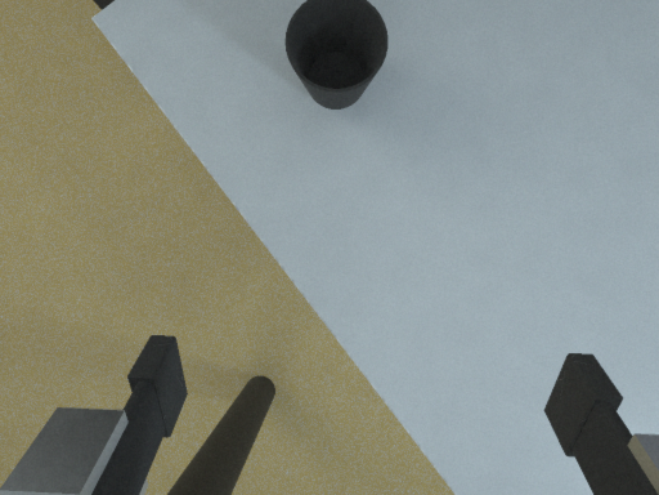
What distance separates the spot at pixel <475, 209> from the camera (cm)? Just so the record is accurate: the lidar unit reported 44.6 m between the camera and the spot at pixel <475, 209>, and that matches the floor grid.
It looks closer to 44.6 cm, so I'd double-check that 44.6 m.
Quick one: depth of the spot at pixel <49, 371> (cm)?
125.6 cm
